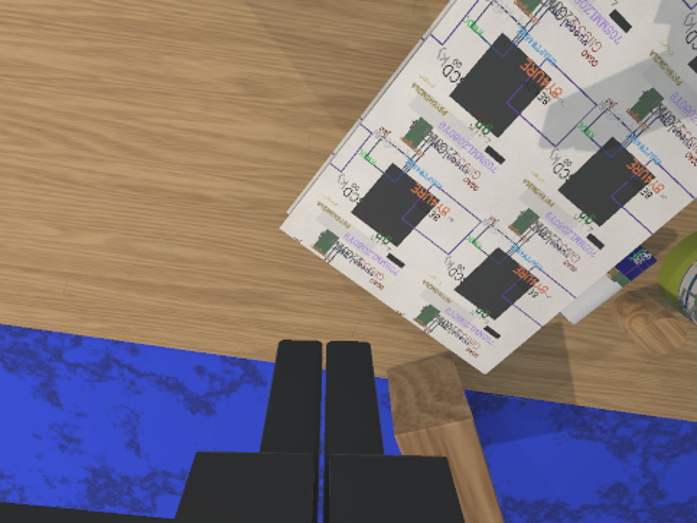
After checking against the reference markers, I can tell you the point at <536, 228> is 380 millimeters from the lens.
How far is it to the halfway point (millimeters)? 190 millimeters.
